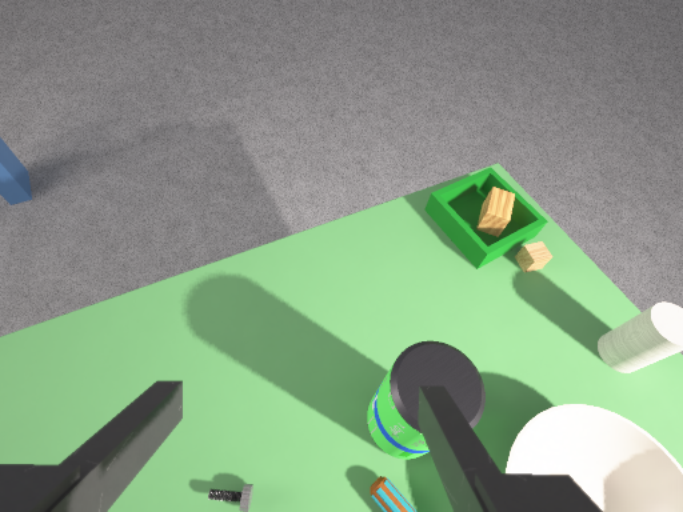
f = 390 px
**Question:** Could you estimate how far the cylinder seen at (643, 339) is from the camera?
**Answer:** About 14.5 inches from the camera.

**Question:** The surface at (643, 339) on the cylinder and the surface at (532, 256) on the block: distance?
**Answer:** The distance is about 5.1 inches.

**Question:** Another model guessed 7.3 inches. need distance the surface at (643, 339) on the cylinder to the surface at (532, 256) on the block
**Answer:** 5.1 inches

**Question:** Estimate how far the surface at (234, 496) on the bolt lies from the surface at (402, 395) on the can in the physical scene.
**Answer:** It's about 6.7 inches.

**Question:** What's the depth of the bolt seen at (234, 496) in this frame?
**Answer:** That's 12.4 inches.

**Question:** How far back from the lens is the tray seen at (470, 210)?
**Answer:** The depth is 20.3 inches.

